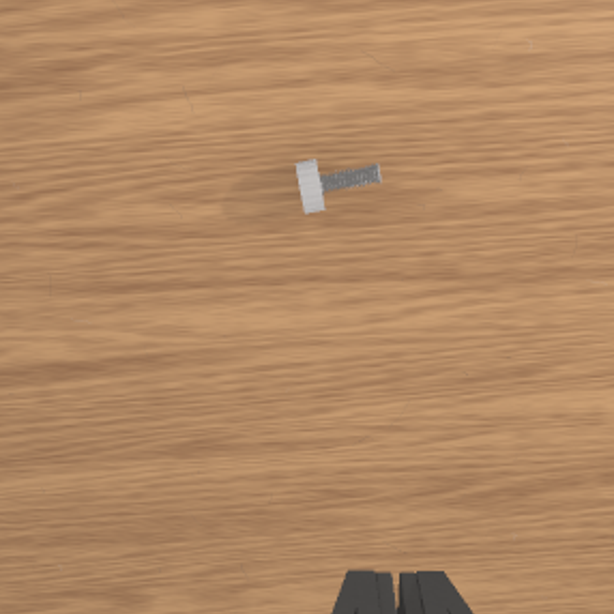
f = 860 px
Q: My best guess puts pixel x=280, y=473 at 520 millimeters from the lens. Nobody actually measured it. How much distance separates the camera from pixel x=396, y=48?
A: approx. 328 millimeters
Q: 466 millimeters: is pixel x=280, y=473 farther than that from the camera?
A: no
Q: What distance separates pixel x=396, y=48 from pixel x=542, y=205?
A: approx. 83 millimeters
